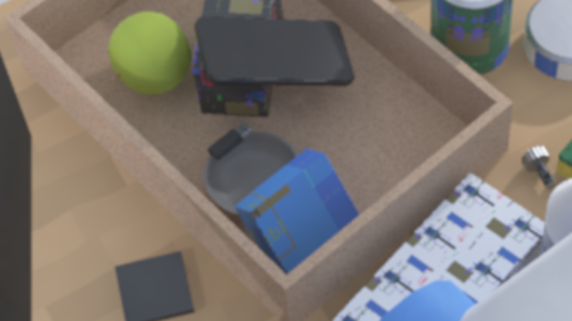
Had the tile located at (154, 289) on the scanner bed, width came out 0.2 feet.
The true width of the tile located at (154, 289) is 0.2 feet.
